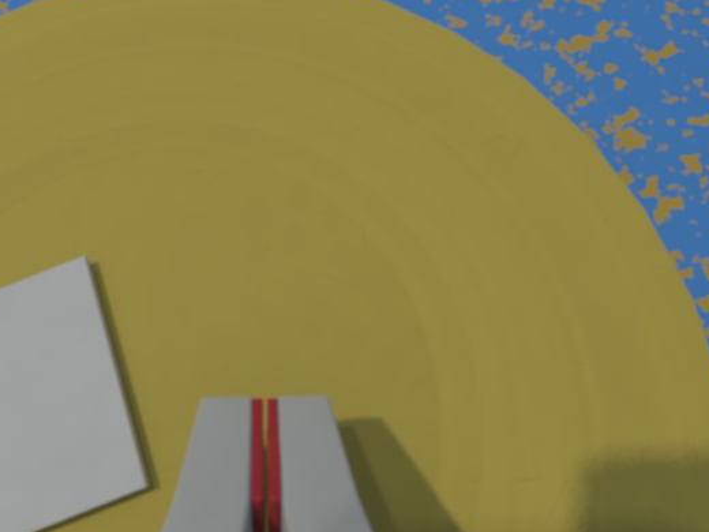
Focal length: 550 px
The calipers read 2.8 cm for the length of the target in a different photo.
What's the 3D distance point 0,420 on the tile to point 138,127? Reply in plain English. ~8.4 cm
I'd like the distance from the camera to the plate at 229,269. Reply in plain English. Estimated at 13.6 cm.
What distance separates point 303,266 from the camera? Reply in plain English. Around 13.7 cm.
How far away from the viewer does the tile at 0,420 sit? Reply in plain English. Close to 11.7 cm.
